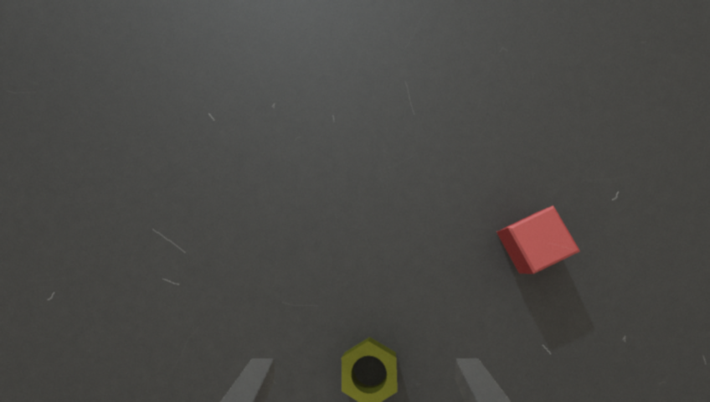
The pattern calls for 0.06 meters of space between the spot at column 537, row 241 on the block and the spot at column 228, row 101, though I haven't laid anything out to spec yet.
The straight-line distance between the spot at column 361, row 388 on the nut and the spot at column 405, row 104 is 0.15 meters.
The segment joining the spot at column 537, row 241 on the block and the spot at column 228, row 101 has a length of 0.18 meters.
